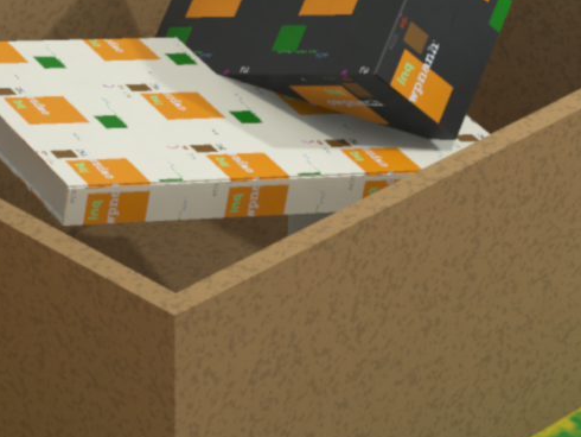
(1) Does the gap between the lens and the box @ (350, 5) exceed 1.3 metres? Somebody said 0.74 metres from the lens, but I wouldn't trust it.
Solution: Yes
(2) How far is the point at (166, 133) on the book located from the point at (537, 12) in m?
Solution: They're about 0.27 metres apart.
